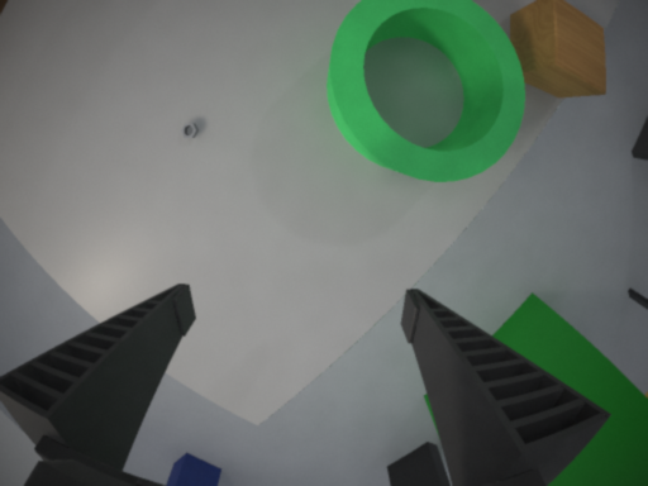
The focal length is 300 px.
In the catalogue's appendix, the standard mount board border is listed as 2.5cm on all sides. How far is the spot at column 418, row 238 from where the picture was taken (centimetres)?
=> 19.8
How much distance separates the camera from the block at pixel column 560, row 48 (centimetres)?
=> 10.7
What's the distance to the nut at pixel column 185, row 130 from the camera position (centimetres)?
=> 16.8
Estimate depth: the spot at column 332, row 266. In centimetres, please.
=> 20.3
